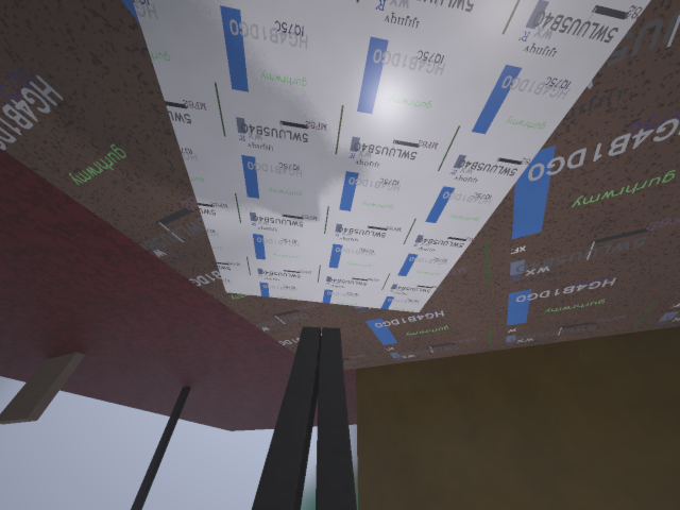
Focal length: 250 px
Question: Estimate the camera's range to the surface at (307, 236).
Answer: 7.8 inches

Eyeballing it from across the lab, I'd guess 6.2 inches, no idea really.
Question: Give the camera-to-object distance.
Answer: 7.8 inches

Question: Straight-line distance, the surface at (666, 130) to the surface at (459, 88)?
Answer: 4.7 inches

